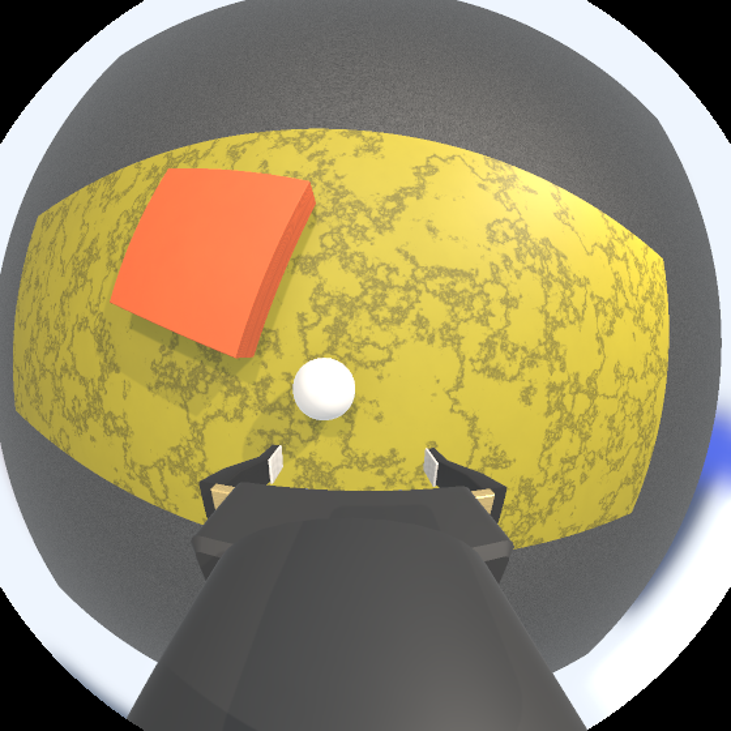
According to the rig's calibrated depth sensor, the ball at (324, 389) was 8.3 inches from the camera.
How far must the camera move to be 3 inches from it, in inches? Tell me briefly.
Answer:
That would be 5.3 inches.
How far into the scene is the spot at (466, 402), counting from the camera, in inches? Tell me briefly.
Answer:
Seen from the camera, the spot at (466, 402) lies at a depth of 10.7 inches.
